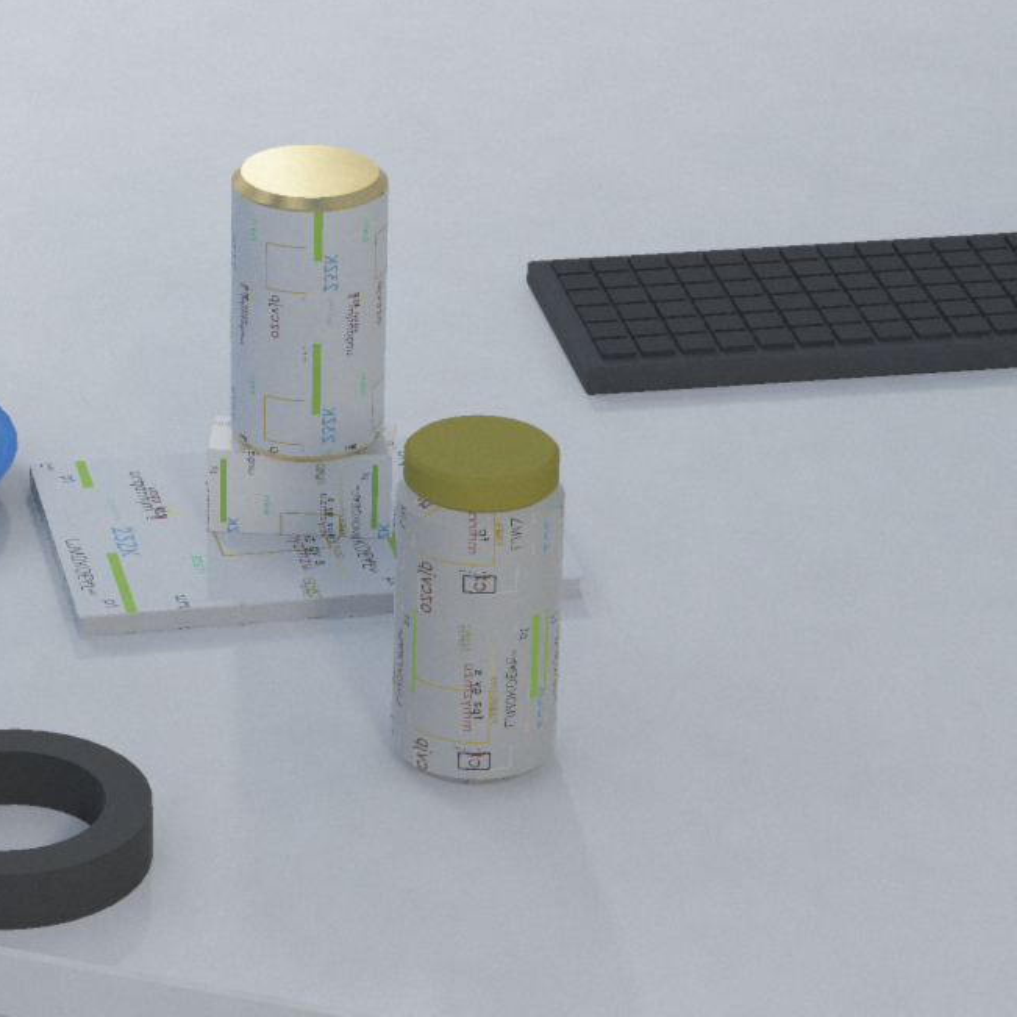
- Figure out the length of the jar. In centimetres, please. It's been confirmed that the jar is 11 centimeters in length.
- It's 11 centimeters long.
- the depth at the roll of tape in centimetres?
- It's 134 centimeters away.
